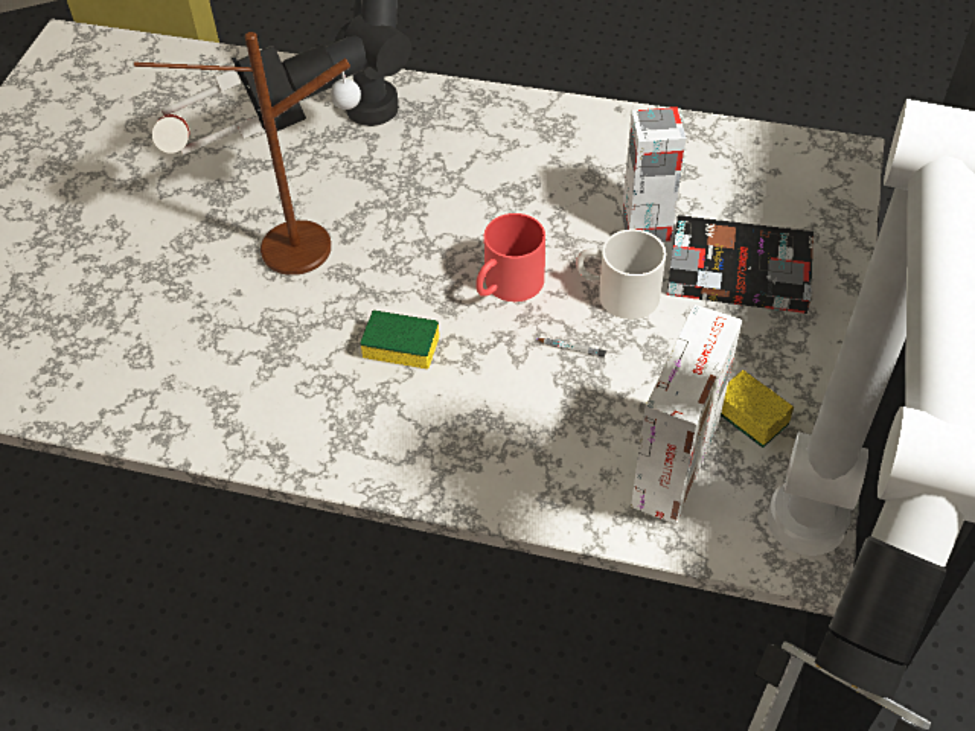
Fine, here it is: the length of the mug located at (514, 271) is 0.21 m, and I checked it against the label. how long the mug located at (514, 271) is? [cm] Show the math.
Physical size = 21.0 cm (your figure)
Answer: 21.0 cm
